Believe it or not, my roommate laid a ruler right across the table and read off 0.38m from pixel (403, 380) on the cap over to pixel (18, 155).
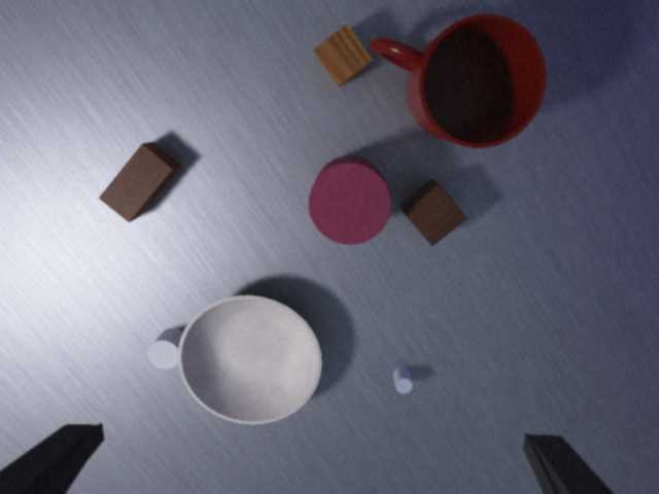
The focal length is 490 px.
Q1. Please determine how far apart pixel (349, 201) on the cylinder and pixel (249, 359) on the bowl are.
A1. A straight line from pixel (349, 201) on the cylinder to pixel (249, 359) on the bowl would be 0.19m long.

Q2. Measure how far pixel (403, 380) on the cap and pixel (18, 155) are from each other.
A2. A straight line from pixel (403, 380) on the cap to pixel (18, 155) would be 0.38m long.

